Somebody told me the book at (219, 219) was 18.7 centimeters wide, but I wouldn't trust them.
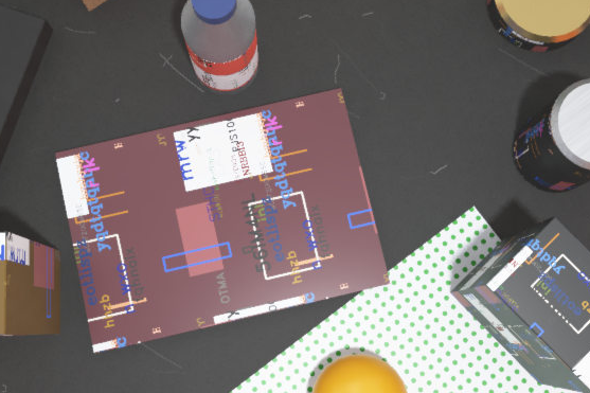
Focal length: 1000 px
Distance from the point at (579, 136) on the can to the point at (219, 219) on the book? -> ~28.2 centimeters
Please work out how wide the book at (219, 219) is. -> I'd estimate 16.1 centimeters.
